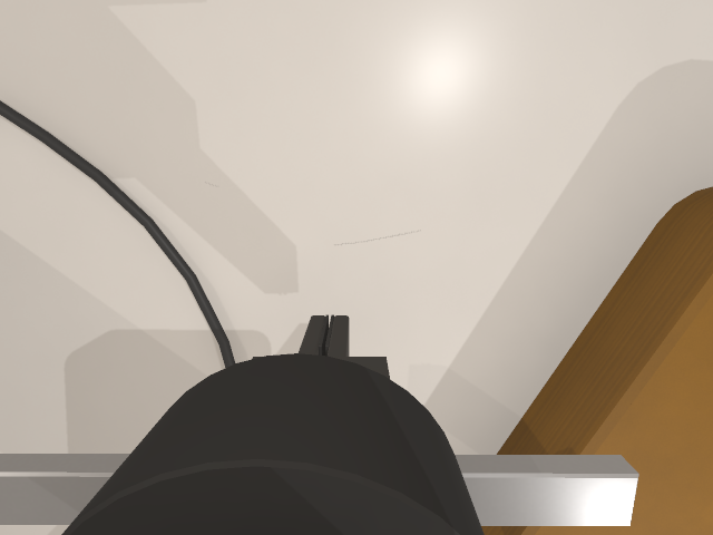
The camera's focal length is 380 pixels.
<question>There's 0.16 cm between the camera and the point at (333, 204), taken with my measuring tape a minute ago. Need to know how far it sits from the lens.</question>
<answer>That 0.16 cm doesn't fit this picture. I'd estimate 0.16 meters.</answer>
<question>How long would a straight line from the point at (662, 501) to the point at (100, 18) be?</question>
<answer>approximately 0.32 meters</answer>
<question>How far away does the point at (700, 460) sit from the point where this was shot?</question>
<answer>approximately 0.18 meters</answer>
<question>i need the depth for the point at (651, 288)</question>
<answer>approximately 0.15 meters</answer>
